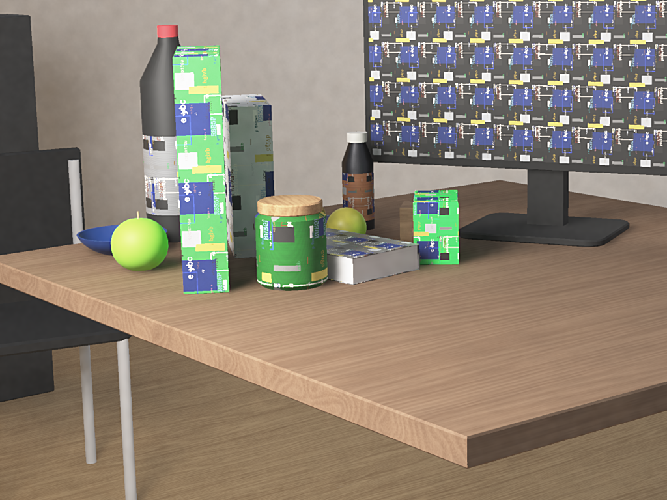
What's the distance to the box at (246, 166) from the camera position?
2.08 m.
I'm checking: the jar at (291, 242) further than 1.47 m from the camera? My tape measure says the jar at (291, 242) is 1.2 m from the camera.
Nope.
